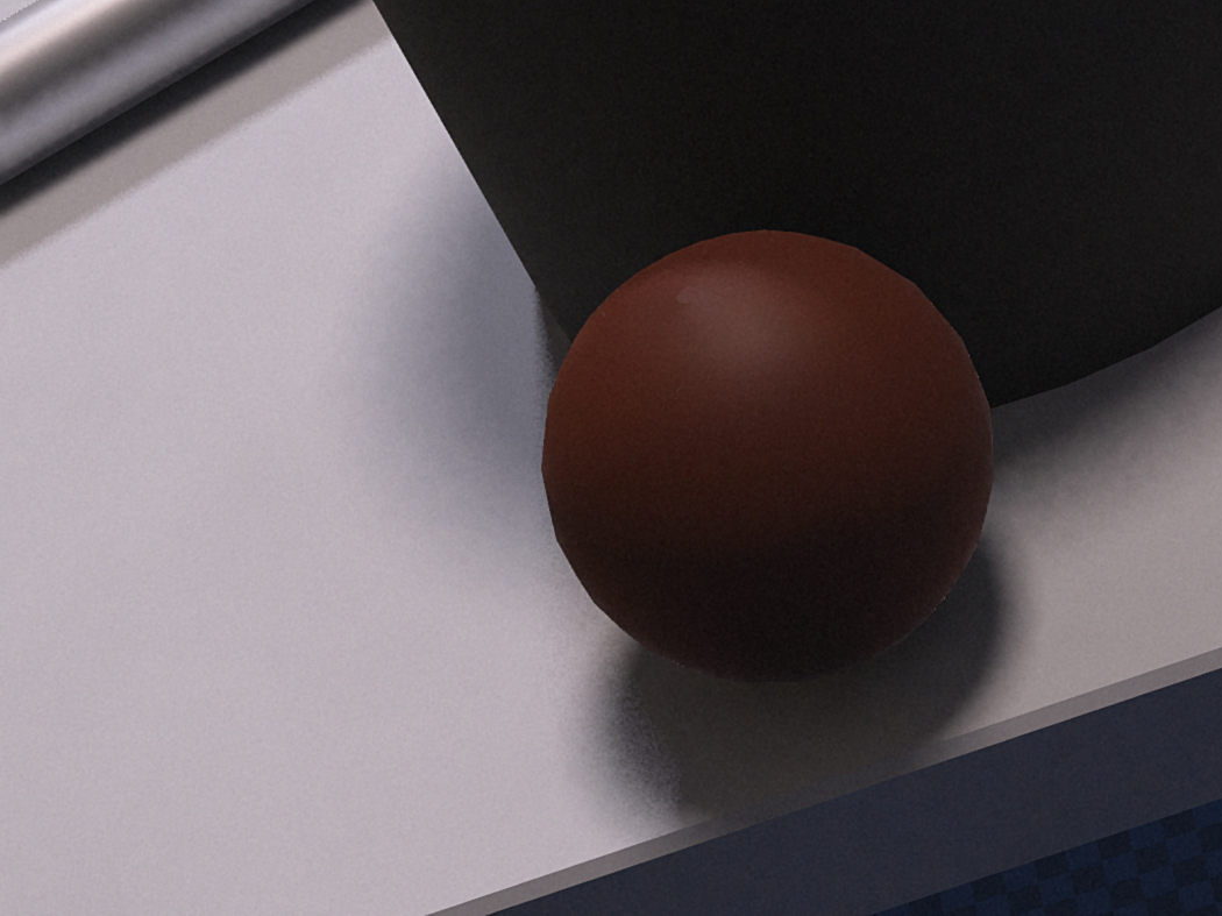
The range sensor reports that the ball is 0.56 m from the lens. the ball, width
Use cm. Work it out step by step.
Depth ≈ 56.0 cm (given)
Opposite edges: (542, 456), (993, 456)
Size in pixels = 993 - 542 = 451 px
Focal length ≈ 4140 px
Physical size = depth × size in pixels / focal length = 56.0 × 451 / 4140 = 6.1 cm
